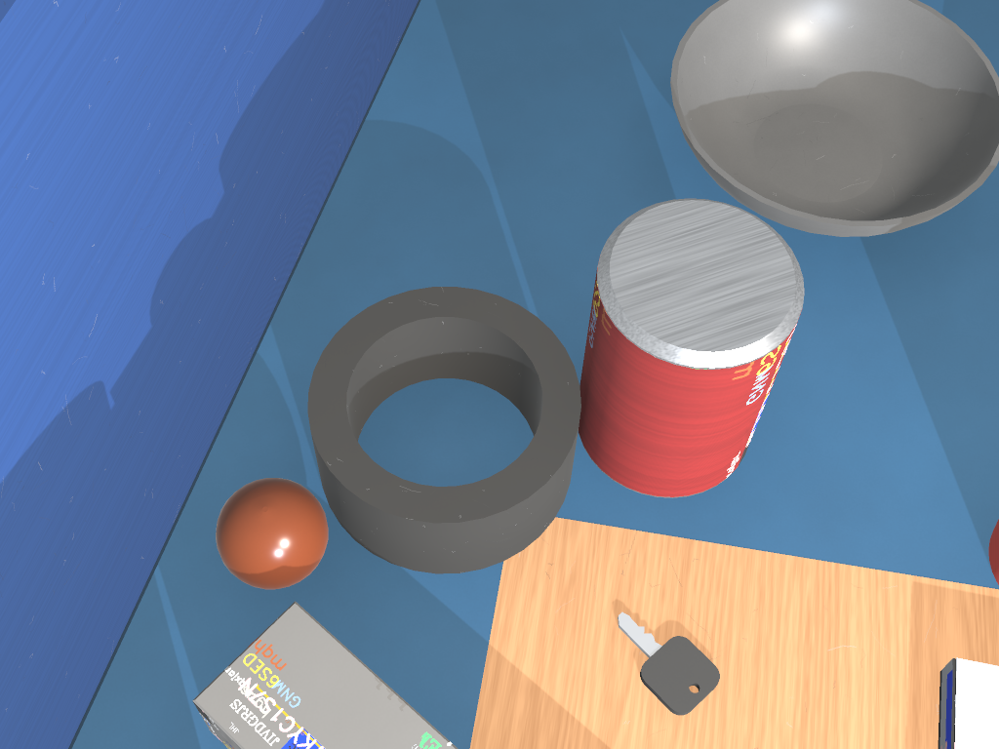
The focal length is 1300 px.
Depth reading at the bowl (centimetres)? 64.5
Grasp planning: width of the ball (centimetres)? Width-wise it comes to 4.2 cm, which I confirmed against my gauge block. 4.2
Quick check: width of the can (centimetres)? 7.1
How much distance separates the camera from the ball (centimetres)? 48.4
